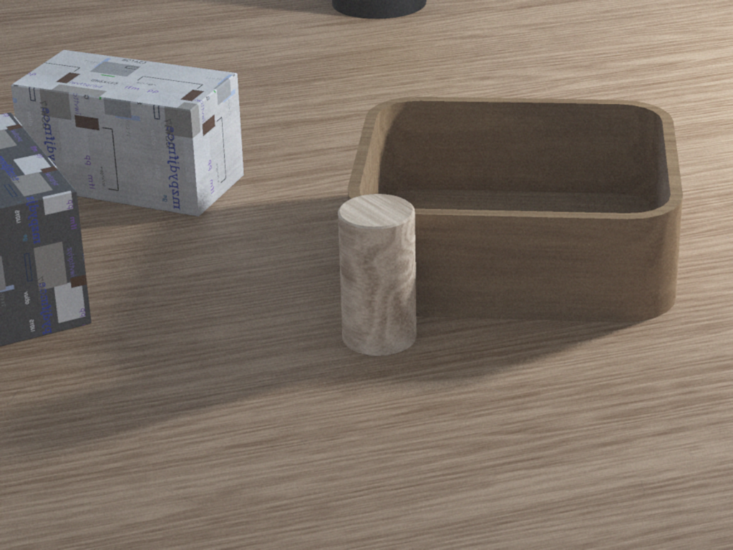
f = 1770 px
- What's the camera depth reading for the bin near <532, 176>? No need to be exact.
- 1.1m.
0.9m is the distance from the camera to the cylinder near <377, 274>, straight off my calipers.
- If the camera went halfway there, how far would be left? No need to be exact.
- 0.45m.
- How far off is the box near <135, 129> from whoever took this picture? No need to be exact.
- 1.06m.
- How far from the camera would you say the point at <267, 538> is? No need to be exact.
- 0.79m.
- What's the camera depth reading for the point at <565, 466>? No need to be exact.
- 0.83m.
